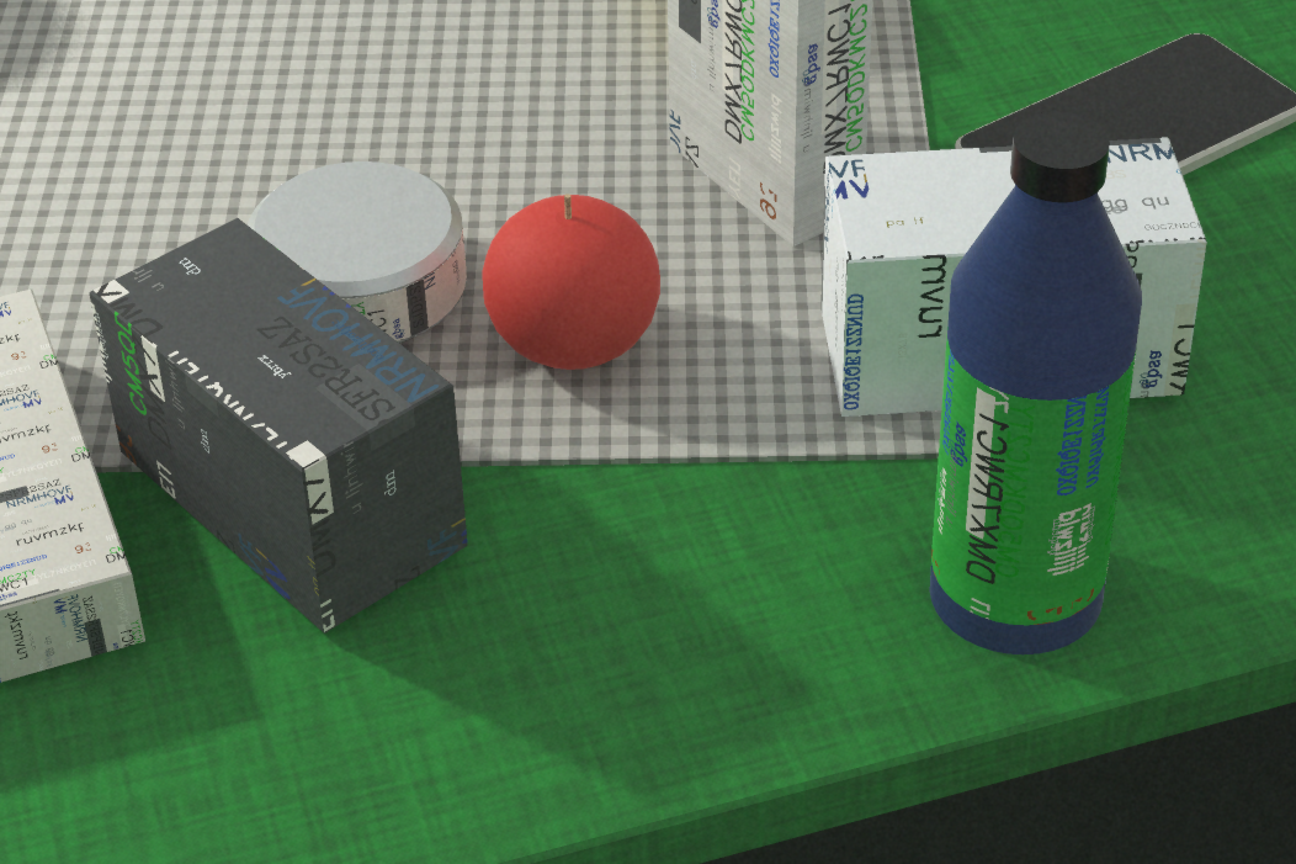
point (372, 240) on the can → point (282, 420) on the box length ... 15.9 cm
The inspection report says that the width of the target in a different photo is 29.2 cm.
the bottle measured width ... 6.1 cm
